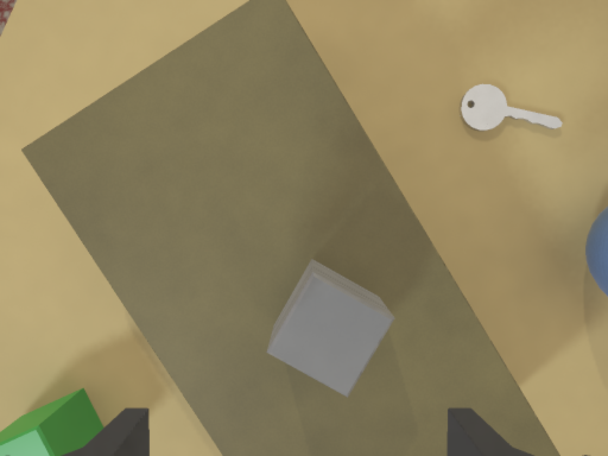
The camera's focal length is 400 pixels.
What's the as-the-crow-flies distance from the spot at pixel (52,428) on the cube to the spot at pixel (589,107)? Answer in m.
0.325

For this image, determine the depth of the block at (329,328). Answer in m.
0.134

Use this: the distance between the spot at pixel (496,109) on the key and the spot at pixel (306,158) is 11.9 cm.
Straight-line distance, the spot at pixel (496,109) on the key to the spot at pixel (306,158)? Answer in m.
0.119

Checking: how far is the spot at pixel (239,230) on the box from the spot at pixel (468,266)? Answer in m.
0.134

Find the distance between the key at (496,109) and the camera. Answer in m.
0.212

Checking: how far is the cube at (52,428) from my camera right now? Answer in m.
0.196

